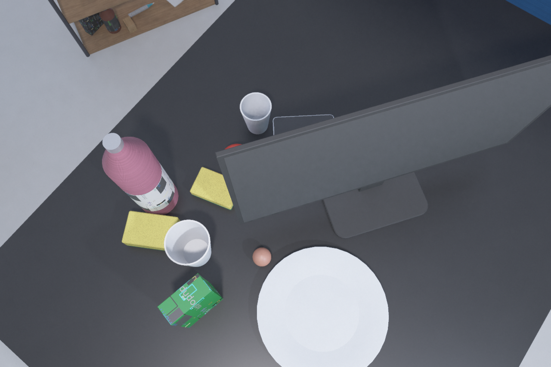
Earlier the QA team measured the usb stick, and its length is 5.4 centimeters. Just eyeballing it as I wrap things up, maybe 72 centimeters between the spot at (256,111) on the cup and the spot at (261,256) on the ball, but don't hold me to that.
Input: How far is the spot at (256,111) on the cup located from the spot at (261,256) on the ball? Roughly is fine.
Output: 35 centimeters.
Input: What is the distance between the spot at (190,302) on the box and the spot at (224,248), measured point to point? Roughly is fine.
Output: 22 centimeters.
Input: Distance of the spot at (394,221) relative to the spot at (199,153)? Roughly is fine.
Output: 47 centimeters.
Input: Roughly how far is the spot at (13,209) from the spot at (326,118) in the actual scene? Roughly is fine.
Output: 137 centimeters.
